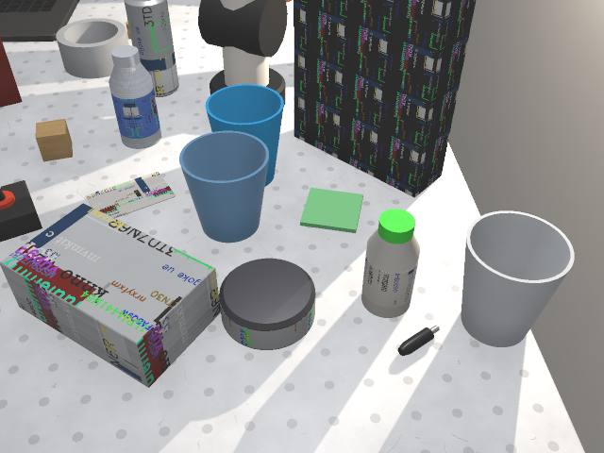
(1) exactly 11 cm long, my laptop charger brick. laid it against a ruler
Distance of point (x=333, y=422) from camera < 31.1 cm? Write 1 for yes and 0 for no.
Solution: 0
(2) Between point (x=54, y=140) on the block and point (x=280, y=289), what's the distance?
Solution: That's roughly 36.3 cm.
